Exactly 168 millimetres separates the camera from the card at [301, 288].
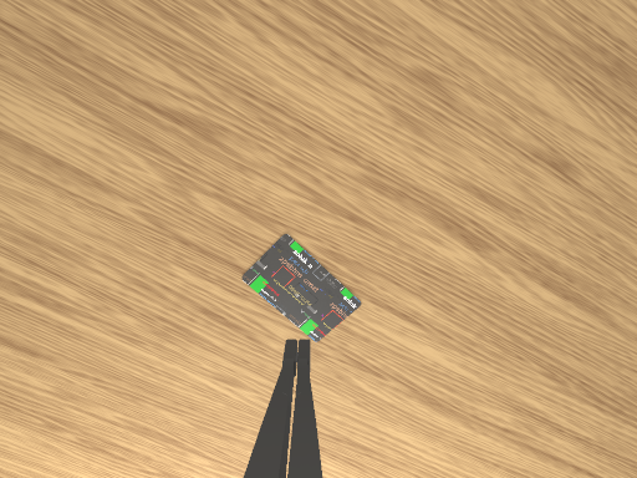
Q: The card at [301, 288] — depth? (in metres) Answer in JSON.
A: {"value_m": 0.168}
